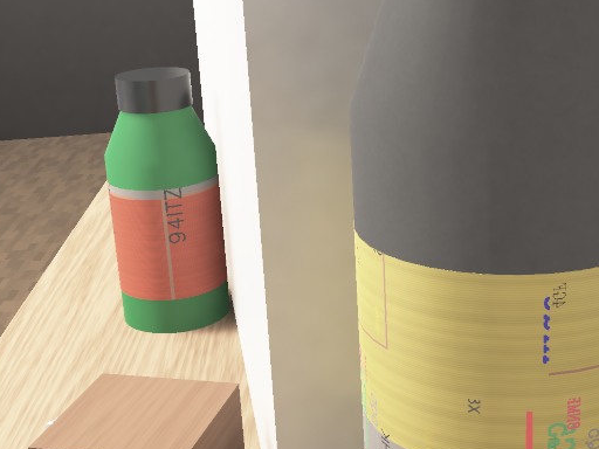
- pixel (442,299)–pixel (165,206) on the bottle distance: 10.2 inches
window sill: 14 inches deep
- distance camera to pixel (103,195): 25.4 inches
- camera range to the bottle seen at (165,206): 16.9 inches
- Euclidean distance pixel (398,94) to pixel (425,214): 0.8 inches
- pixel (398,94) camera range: 7.1 inches
